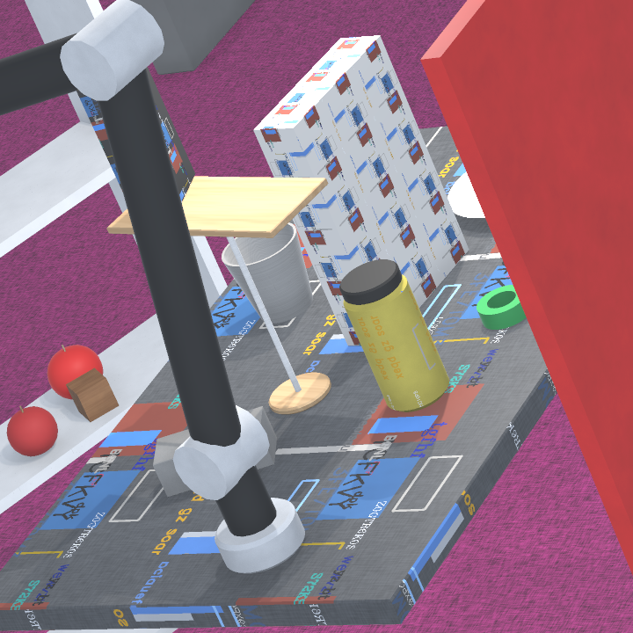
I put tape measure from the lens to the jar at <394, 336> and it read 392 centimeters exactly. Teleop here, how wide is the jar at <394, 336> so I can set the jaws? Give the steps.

Depth = 392.0 cm (given)
Endpoints: (363, 349), (424, 322)
Apparent size = sqrt((424 - 363)^2 + (349 - 322)^2) = 67 px
Focal length ≈ 3900 px
Real size = depth * apparent size / focal length = 392.0 * 67 / 3900 = 6.7 cm
